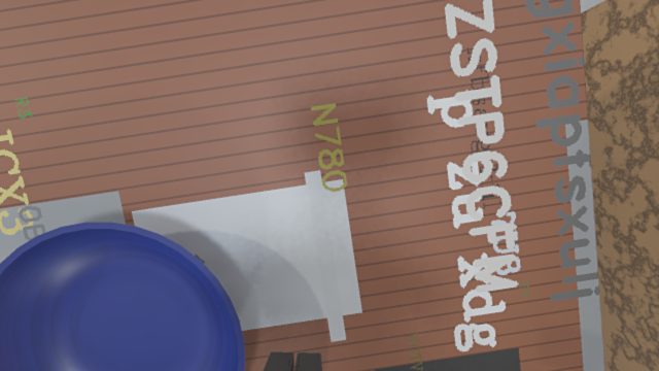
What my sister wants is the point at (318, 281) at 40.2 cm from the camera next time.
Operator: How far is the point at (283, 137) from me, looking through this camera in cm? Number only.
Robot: 17.4
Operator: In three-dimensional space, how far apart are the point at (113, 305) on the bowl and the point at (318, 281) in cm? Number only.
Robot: 10.5
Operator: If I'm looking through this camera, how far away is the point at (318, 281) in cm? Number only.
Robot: 18.2
